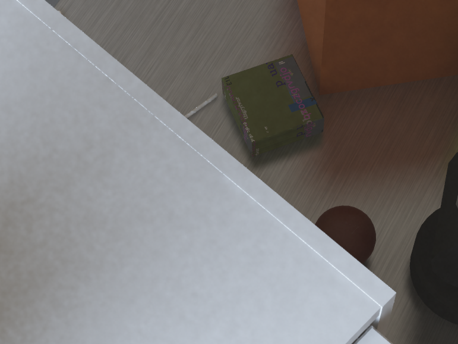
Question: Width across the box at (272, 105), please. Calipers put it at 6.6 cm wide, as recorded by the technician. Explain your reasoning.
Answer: Physical size ≈ 6.6 cm (from the question)
So the width is 6.6 cm.
